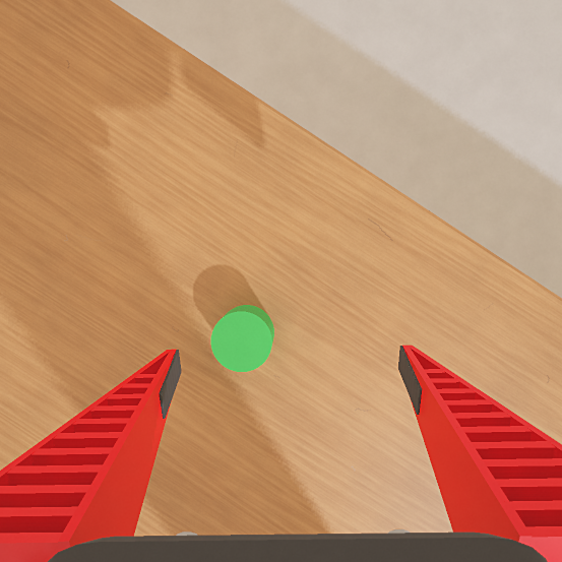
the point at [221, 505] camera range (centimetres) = 29
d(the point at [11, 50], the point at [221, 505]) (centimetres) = 30
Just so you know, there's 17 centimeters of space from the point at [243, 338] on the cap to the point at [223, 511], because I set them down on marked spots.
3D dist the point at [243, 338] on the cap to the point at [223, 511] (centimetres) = 17
